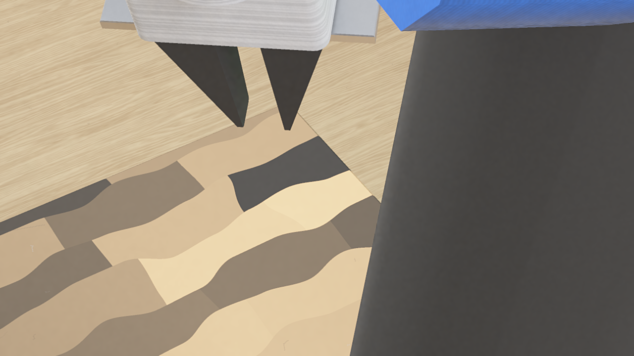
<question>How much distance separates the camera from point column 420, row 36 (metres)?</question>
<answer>0.259m</answer>
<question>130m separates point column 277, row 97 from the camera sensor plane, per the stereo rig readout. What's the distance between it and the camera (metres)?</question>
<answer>About 0.676m, going by the photo. Is 130m a typo?</answer>
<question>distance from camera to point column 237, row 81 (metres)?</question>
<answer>0.69m</answer>
